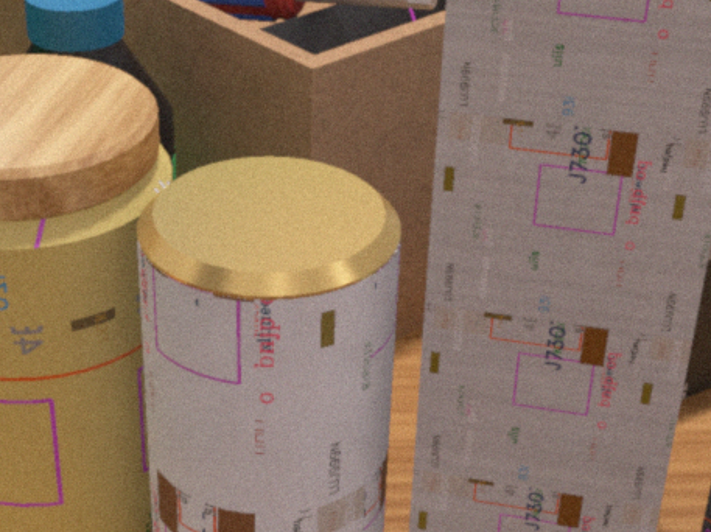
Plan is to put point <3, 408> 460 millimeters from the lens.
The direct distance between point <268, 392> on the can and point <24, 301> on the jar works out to 69 millimeters.
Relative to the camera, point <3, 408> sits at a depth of 382 millimeters.
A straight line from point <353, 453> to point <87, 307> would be 78 millimeters long.
